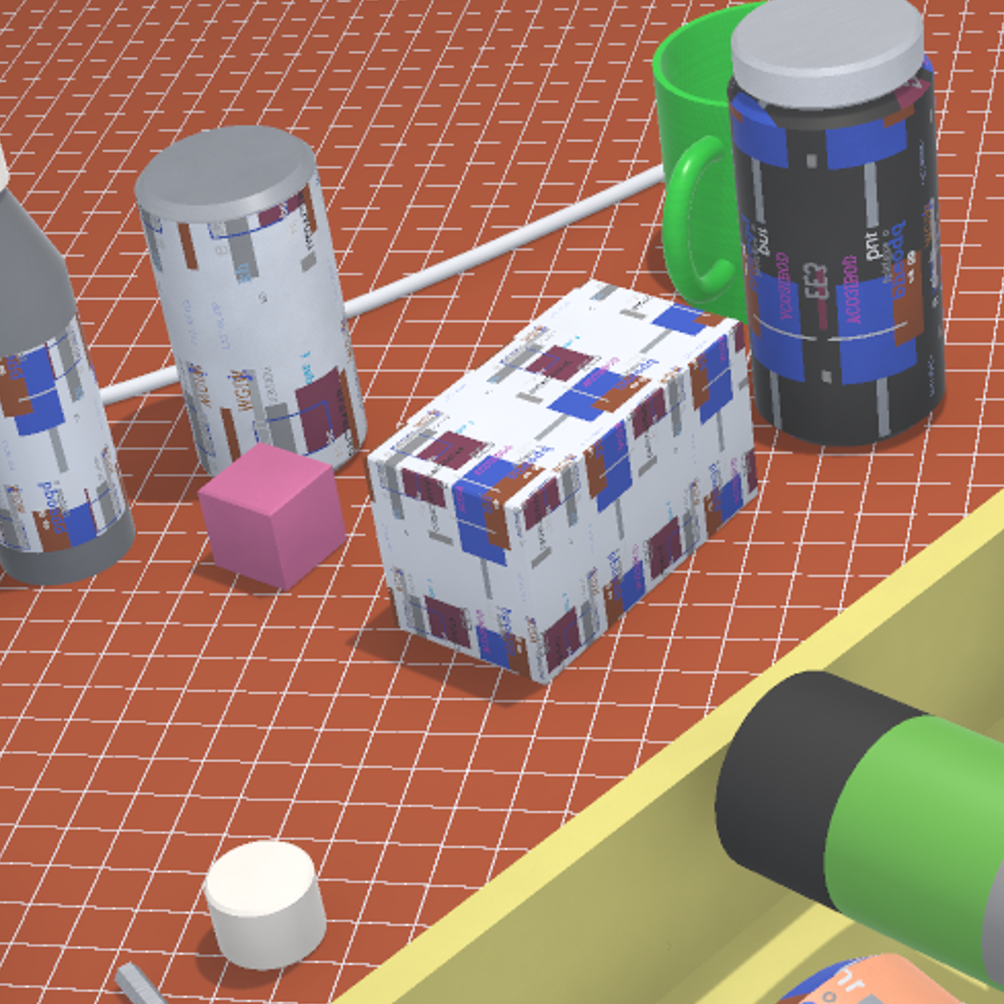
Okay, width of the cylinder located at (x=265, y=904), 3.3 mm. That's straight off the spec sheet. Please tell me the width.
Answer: About 3.3 cm, going by the photo. Is 3.3 mm a typo?
